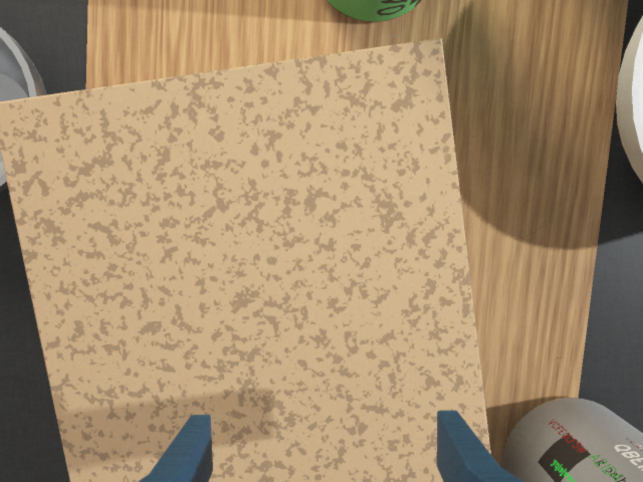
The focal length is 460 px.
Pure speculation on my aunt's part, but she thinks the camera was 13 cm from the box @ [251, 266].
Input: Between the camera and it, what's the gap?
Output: 16.1 cm
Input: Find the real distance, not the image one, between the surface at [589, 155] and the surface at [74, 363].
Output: 25.9 cm
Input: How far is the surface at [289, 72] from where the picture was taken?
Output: 15.5 cm
